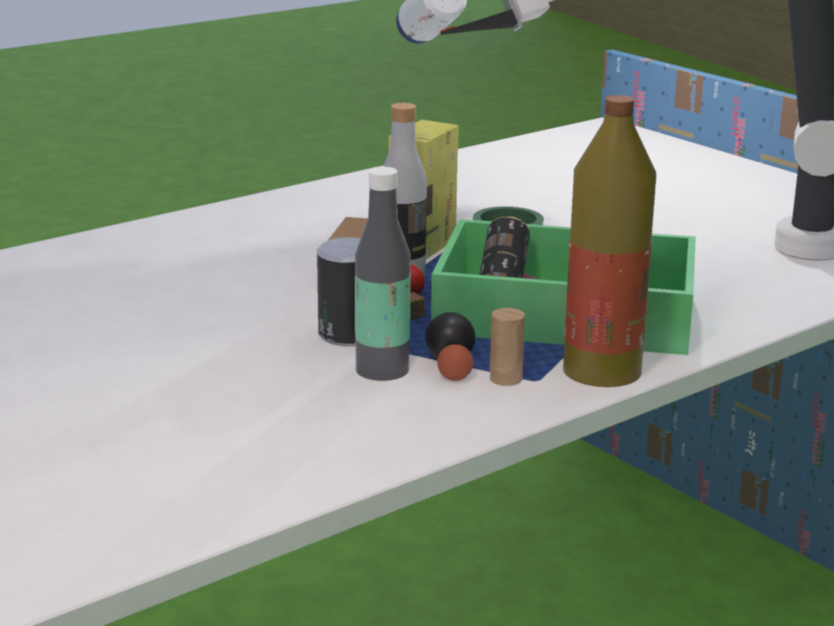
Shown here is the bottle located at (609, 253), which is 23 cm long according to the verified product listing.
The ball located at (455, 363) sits 116 cm from the camera.
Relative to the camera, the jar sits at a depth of 144 cm.
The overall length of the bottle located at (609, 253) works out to 23 cm.
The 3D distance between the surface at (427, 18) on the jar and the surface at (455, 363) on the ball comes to 43 cm.
